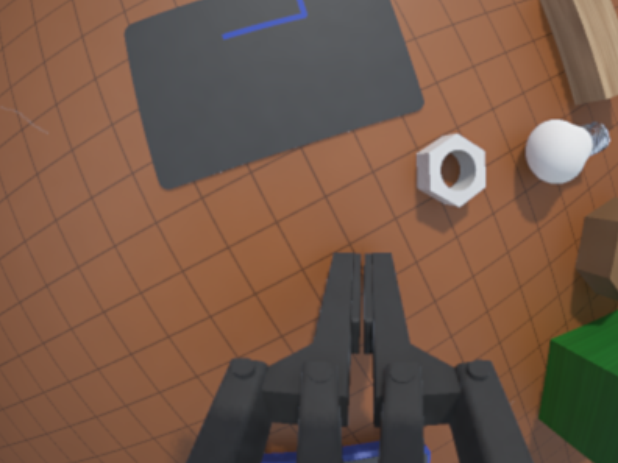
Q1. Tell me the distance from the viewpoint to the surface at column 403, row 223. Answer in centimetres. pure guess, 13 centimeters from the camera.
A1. 11.5 centimeters

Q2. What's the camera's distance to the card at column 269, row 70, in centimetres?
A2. 10.2 centimeters

